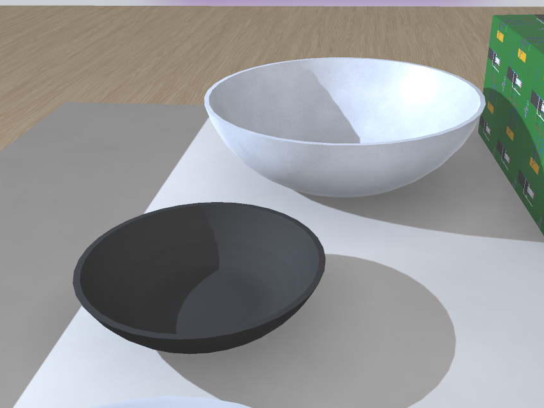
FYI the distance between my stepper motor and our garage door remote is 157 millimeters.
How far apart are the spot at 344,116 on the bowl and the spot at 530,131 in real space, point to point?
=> 151 millimeters or so.
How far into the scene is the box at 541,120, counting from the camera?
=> I'd estimate 363 millimeters.
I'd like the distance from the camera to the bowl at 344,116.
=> 493 millimeters from the camera.
